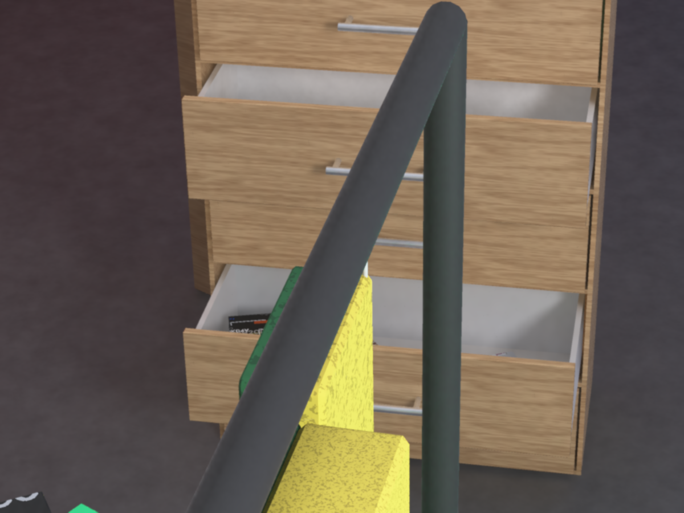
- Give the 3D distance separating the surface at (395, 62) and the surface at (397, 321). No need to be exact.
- roughly 18 inches
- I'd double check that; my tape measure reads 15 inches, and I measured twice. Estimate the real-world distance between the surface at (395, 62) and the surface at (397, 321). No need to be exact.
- 15 inches
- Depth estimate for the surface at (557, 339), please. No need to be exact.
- roughly 83 inches
